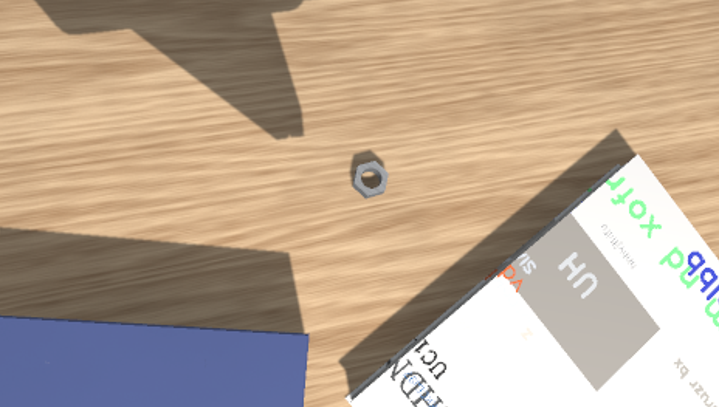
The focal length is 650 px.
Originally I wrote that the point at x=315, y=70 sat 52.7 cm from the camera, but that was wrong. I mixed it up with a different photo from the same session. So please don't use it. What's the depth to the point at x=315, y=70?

34.6 cm

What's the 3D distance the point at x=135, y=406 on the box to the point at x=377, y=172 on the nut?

15.5 cm

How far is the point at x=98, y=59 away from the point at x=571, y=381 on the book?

27.8 cm

